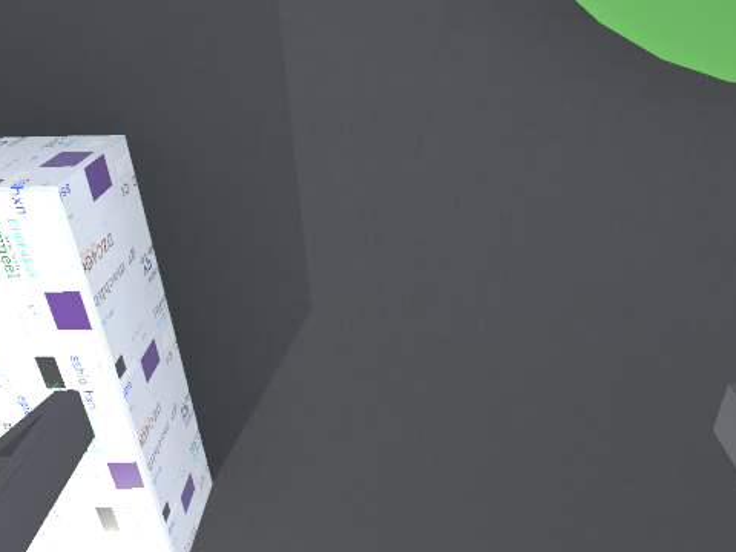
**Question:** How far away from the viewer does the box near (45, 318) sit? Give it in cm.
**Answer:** 13.3cm.

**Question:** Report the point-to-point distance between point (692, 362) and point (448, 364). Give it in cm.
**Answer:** 7.3cm.

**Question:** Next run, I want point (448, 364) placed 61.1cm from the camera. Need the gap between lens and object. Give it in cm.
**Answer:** 17.9cm.

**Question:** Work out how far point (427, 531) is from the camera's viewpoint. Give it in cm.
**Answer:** 21.7cm.

